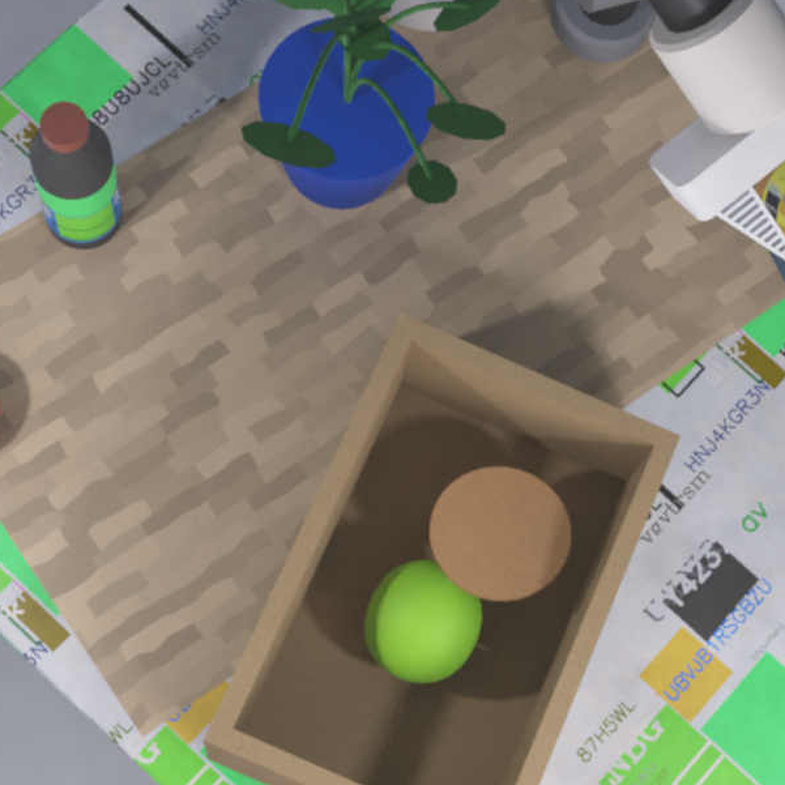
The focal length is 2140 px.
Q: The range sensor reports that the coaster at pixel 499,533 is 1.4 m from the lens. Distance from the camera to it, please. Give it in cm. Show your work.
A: Depth = 140.0 cm (from the question)
Answer: 140.0 cm
